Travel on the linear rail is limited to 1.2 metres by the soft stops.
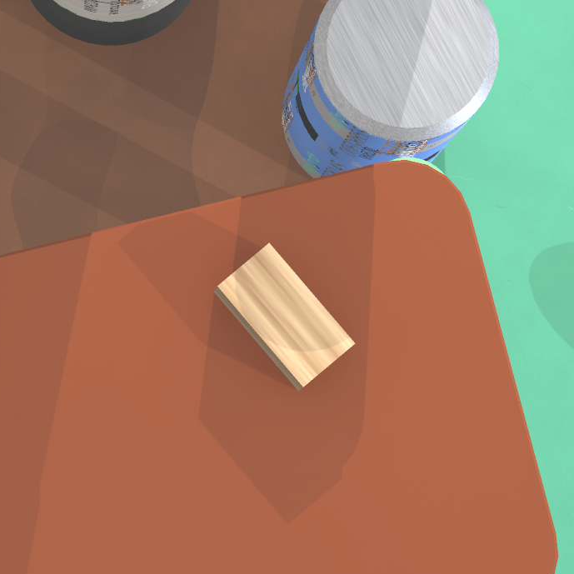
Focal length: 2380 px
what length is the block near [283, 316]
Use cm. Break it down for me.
Depth ≈ 73.3 cm
Endpoints: (241, 266), (326, 367)
Apparent size = √((326 - 241)² + (367 - 266)²) = 132 px
Physical size = depth · apparent size / focal length = 73.3 · 132 / 2380 = 4.1 cm
